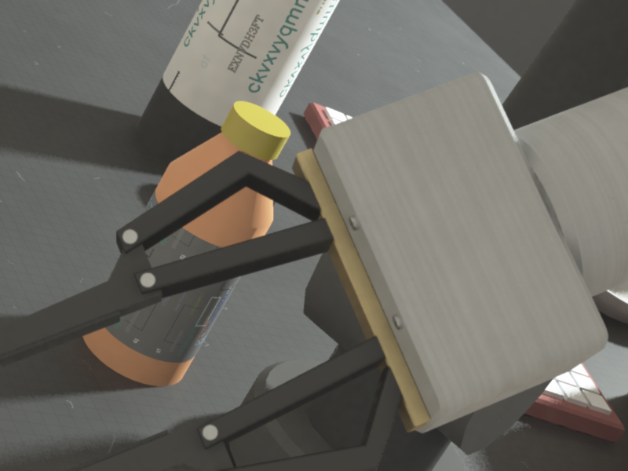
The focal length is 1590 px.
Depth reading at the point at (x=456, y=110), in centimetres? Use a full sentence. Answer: Measured from the camera, the point at (x=456, y=110) is 50.3 cm away.
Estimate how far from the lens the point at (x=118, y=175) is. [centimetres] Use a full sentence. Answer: The depth at the point at (x=118, y=175) is 96.2 cm.
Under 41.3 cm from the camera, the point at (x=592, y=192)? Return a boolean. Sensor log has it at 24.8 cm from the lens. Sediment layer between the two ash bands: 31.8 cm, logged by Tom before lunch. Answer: true
